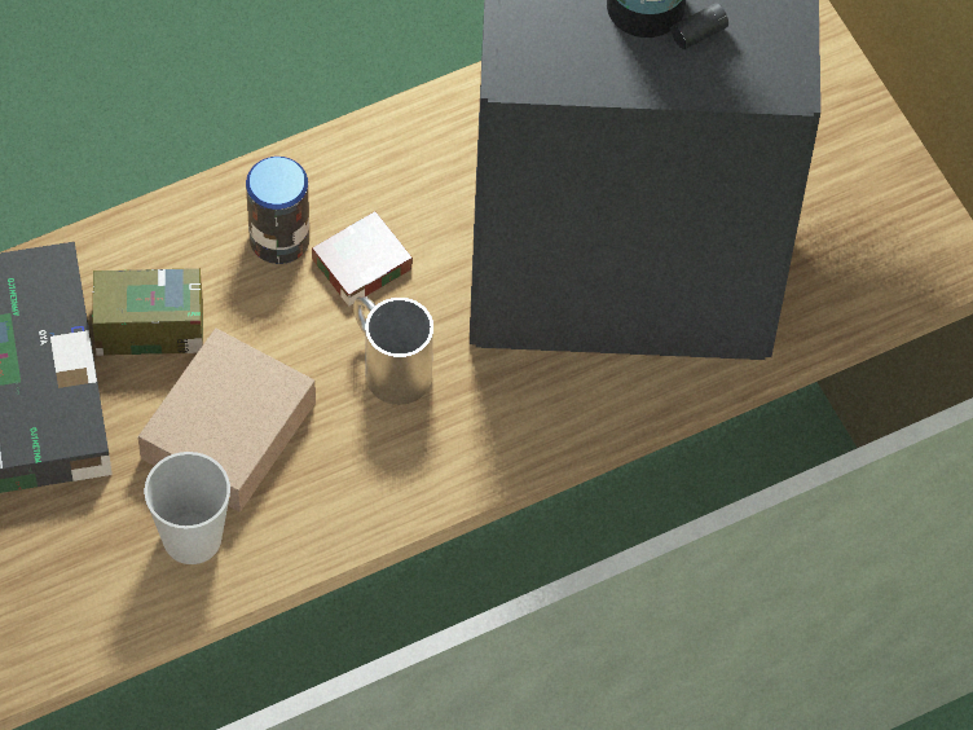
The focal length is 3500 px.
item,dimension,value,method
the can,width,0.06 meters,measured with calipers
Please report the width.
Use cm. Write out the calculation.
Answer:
Physical size = 6.0 cm (as stated)
There's nothing to calculate: the width is 6.0 cm.
